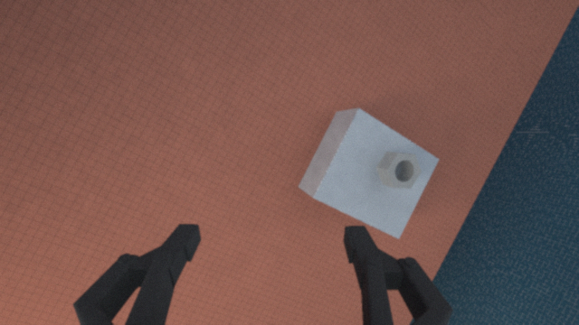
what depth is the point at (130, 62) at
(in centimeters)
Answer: I'd estimate 26.8cm.
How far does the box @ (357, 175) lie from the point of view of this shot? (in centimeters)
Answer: The box @ (357, 175) sits about 28.6cm away.
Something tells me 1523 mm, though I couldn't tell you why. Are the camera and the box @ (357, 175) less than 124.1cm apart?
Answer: yes
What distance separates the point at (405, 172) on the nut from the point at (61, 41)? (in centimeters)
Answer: I'd say 38.6cm.
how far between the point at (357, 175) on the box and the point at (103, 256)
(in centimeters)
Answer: Straight line: 29.9cm.
